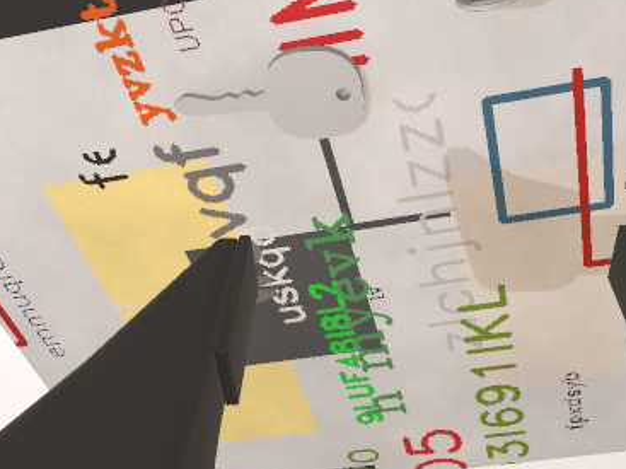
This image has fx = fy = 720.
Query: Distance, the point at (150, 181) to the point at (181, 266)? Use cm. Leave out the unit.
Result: 3.5
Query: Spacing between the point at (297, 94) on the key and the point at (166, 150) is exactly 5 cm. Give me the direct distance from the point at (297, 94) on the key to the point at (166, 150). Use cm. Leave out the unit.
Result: 5
